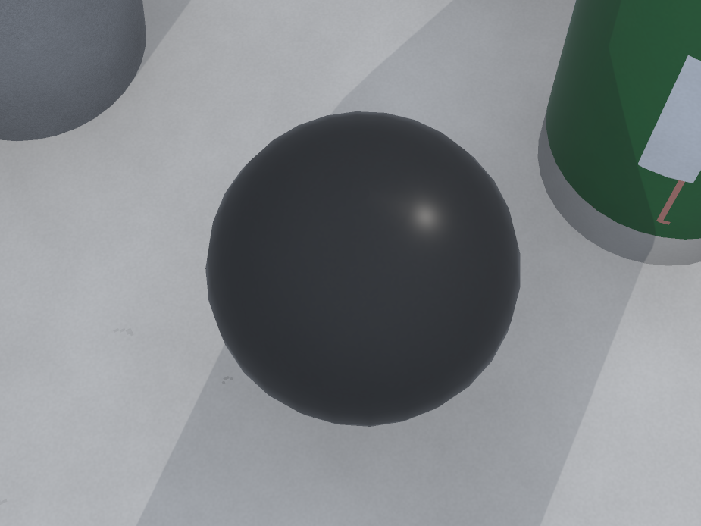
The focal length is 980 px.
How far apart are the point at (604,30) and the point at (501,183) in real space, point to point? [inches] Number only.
2.7

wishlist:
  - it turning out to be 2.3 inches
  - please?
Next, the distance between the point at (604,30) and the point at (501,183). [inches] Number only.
2.7

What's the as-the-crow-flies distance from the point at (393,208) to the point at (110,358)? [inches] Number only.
3.7

